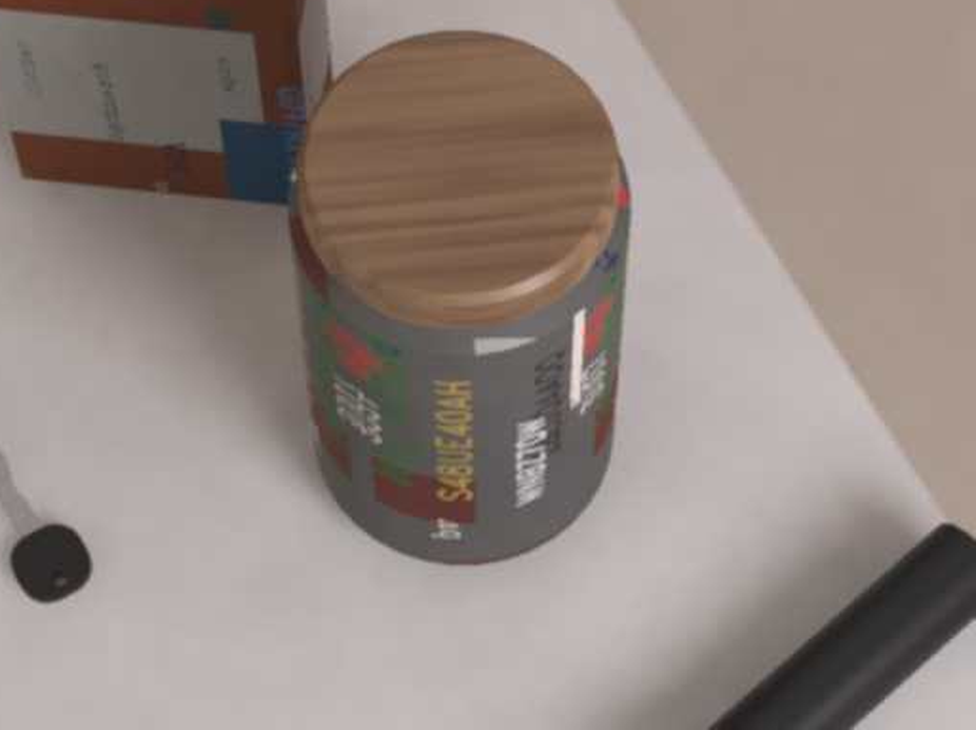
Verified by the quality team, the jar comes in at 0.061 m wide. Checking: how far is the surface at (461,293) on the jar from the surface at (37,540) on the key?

0.144 m

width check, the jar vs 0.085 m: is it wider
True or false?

false

